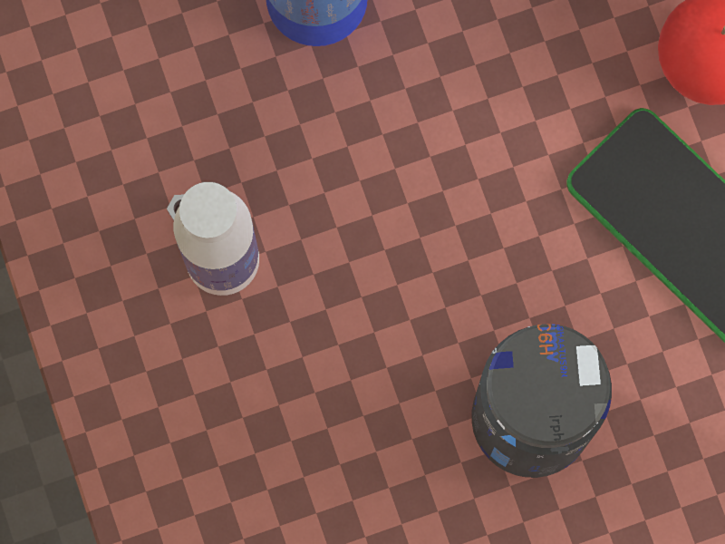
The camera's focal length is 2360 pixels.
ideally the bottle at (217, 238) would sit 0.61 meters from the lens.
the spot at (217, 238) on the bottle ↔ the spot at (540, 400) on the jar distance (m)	0.19
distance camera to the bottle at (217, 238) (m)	1.24
